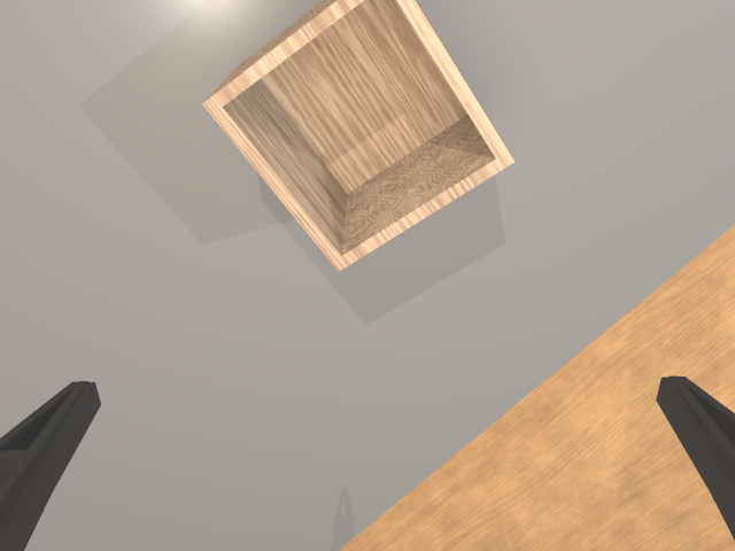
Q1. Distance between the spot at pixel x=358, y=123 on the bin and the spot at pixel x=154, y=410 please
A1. roughly 0.244 m

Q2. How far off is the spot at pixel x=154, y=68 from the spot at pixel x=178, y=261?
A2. roughly 0.112 m

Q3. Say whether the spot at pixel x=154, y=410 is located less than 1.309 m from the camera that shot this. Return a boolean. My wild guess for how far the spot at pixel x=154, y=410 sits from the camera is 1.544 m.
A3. true

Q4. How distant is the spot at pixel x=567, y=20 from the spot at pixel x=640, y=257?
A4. roughly 0.147 m

